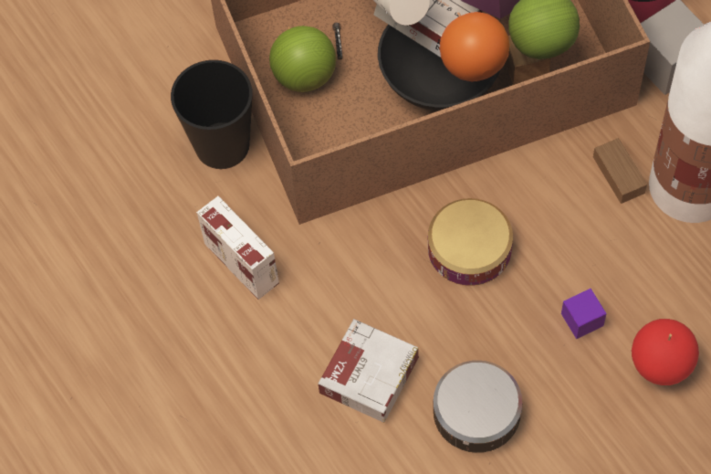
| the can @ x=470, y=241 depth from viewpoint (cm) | 170 |
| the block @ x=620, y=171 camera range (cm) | 176 |
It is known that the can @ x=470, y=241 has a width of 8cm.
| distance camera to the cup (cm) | 170 |
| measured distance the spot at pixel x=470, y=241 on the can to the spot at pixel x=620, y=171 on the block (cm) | 17 |
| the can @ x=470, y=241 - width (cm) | 8 |
